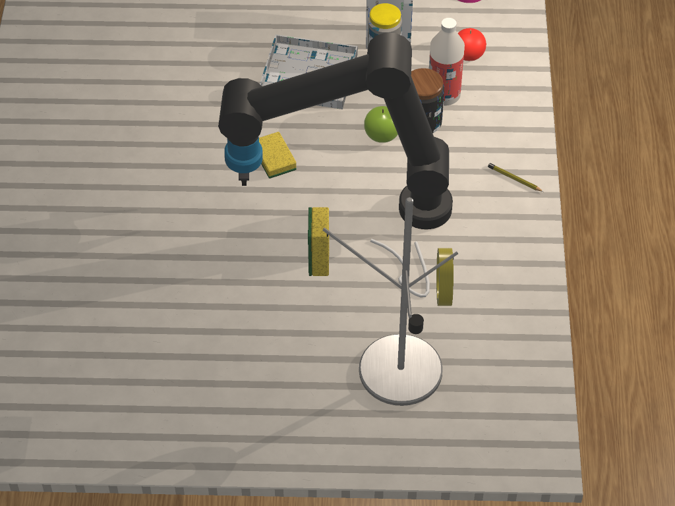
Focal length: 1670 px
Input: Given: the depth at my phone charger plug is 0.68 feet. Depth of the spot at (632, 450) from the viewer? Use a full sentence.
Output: Seen from the camera, the spot at (632, 450) lies at a depth of 12.3 feet.
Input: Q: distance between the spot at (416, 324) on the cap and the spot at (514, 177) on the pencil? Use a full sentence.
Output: The distance from the spot at (416, 324) on the cap to the spot at (514, 177) on the pencil is 2.5 feet.
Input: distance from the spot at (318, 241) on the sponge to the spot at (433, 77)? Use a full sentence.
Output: The Euclidean distance from the spot at (318, 241) on the sponge to the spot at (433, 77) measures 2.1 feet.
